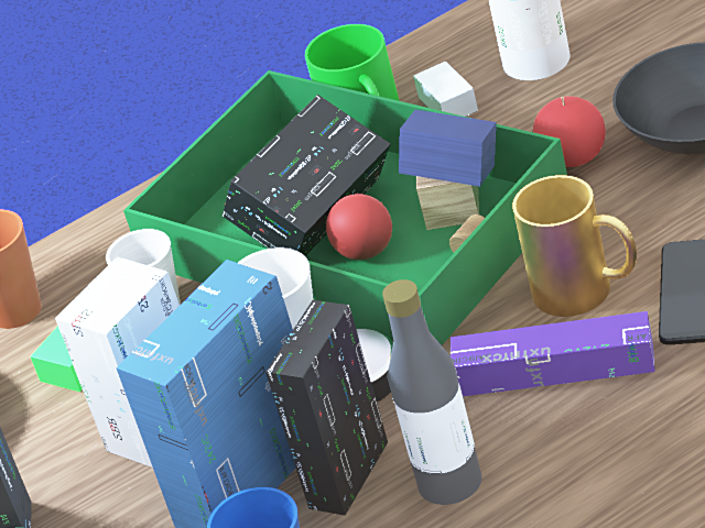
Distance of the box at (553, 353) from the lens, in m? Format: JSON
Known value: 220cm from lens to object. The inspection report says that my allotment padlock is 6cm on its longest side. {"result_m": 2.2}
